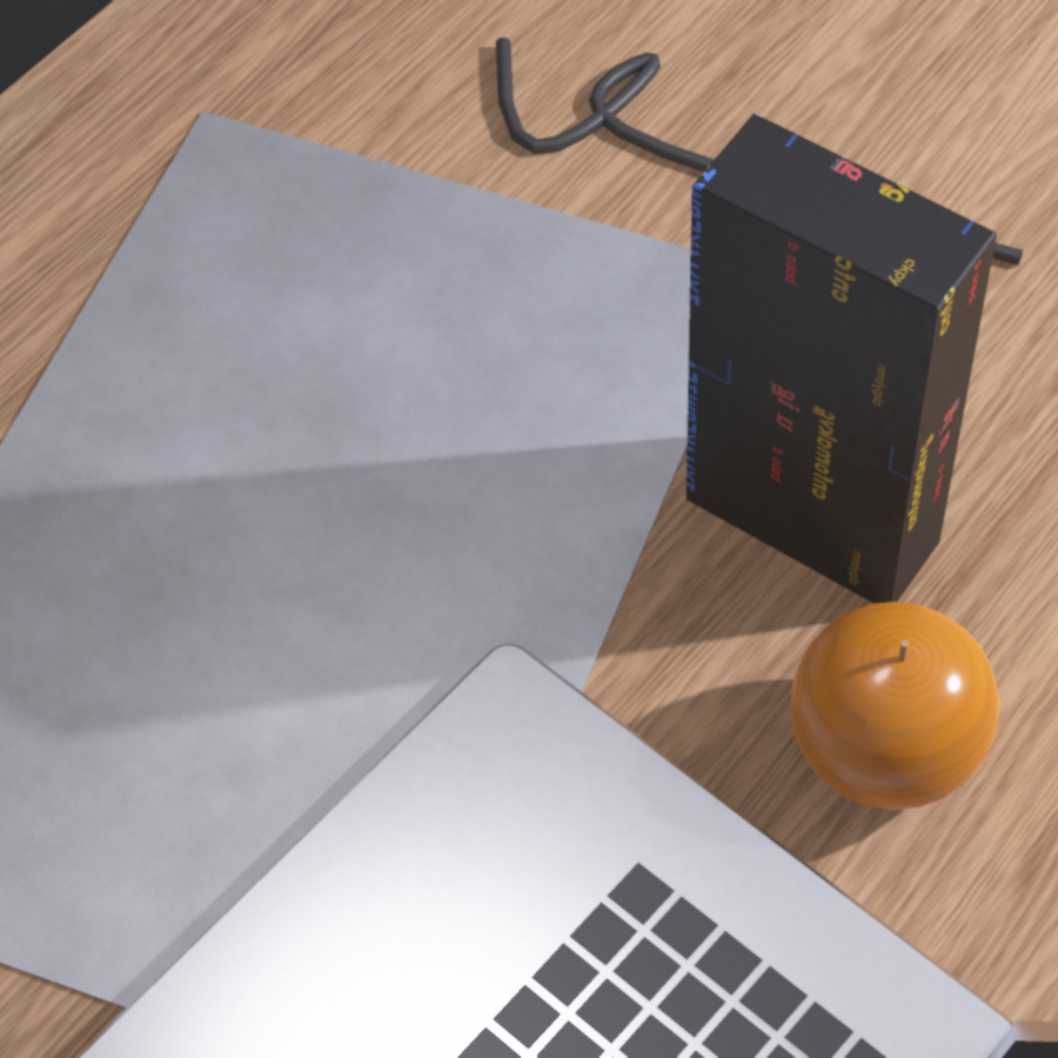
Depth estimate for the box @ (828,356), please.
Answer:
The box @ (828,356) sits about 791 mm away.
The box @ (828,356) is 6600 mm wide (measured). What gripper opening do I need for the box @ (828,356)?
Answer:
It looks closer to 96 mm, so I'd double-check that 6600 mm.
